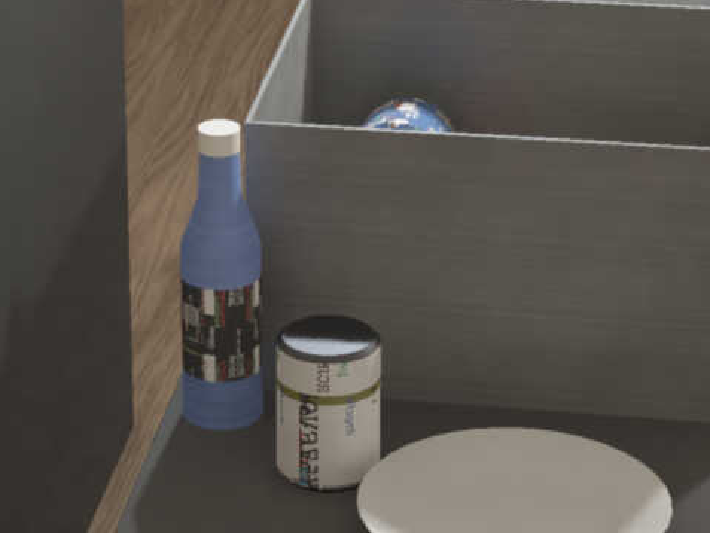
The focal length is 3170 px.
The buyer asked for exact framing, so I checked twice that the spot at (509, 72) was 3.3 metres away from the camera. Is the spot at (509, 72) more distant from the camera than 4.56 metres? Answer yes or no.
no
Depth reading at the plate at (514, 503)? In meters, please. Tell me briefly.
The range from the camera to the plate at (514, 503) is 2.86 metres.
